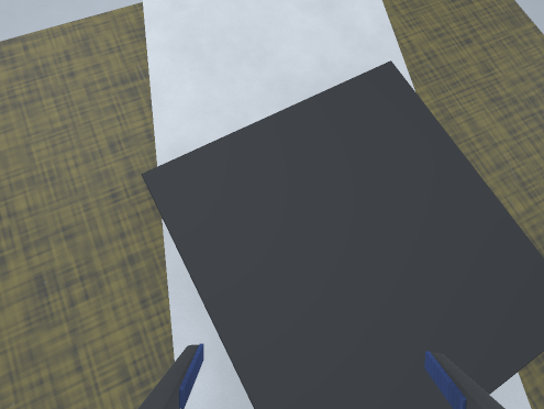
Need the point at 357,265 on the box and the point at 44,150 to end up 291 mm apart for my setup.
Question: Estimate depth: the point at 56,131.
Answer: 251 mm.

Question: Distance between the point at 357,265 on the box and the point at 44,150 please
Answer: It's about 221 mm.

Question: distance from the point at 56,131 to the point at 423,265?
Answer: The distance is about 259 mm.

